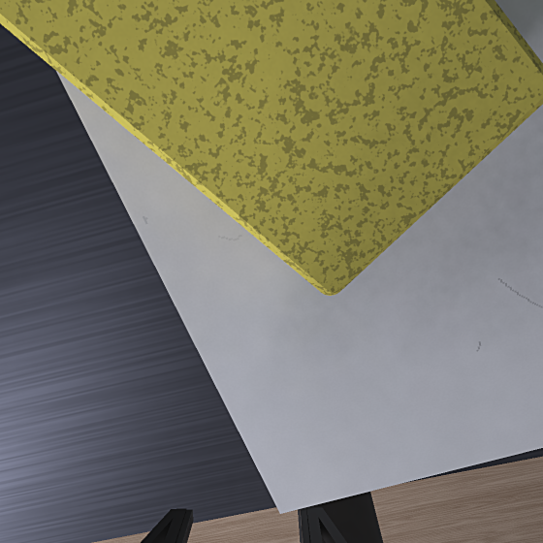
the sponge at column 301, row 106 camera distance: 0.089 metres
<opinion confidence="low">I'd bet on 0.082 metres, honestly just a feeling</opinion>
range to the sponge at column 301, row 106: 0.089 metres
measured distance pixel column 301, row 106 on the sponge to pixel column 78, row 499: 0.182 metres
